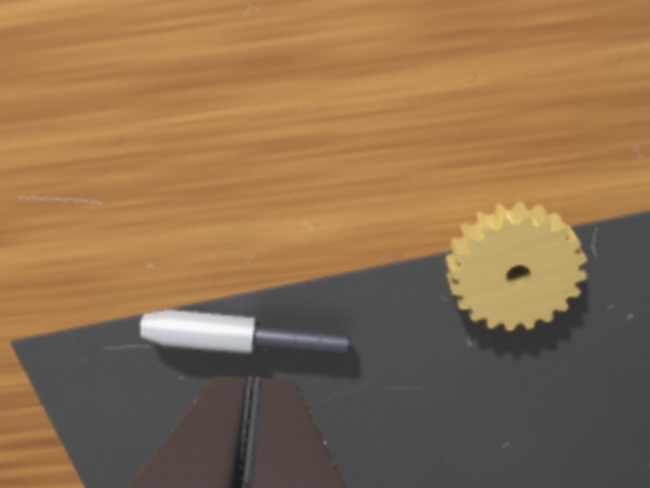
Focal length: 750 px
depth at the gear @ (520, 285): 22 centimetres
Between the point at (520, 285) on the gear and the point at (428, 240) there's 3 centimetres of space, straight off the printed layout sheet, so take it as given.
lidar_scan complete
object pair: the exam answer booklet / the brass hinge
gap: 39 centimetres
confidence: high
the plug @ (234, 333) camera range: 23 centimetres
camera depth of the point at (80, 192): 22 centimetres
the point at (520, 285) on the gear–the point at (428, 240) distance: 3 centimetres
